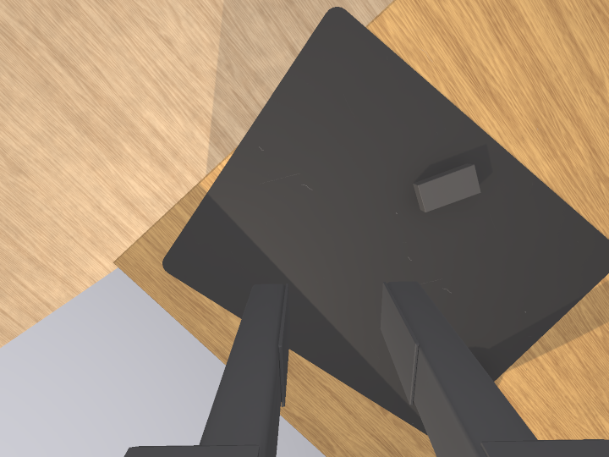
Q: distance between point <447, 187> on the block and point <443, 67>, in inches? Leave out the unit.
5
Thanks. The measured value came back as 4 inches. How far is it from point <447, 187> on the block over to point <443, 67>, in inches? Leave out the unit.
4
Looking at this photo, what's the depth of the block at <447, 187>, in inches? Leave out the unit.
11.1
